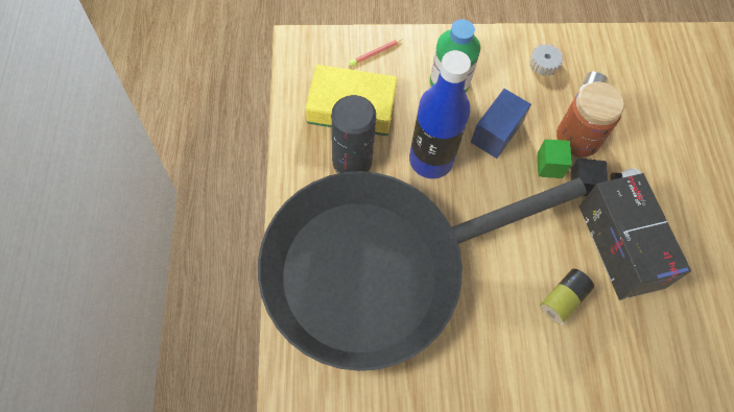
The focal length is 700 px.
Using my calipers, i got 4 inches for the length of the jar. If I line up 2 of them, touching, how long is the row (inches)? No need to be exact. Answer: 8 inches
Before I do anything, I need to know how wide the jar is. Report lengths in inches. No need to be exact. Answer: approximately 2 inches
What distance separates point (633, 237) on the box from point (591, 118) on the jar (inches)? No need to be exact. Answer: approximately 6 inches
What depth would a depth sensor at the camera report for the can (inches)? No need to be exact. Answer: approximately 32 inches
